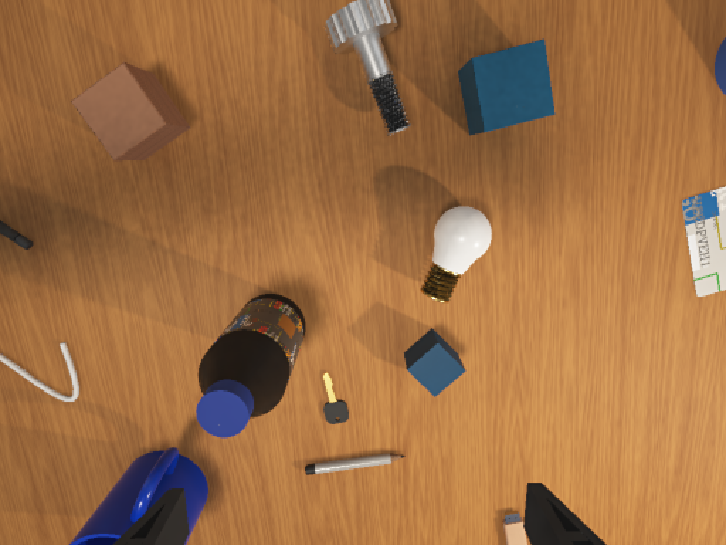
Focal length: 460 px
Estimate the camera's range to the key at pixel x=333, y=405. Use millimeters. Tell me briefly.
416 millimetres or so.
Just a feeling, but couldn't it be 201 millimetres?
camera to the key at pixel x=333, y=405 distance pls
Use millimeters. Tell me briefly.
Looks like 416 millimetres.
